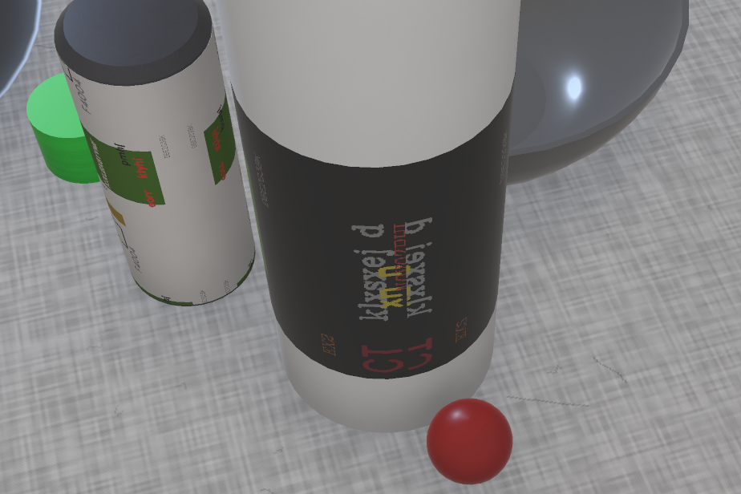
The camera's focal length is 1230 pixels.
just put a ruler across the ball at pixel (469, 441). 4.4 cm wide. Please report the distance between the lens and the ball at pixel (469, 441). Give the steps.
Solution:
Real size = 4.4 cm (as stated)
Edge pixels: (427, 441), (512, 441)
Apparent size = 512 - 427 = 85 px
Distance = focal length · real size / apparent size = 1230 · 4.4 / 85 = 63.7 cm
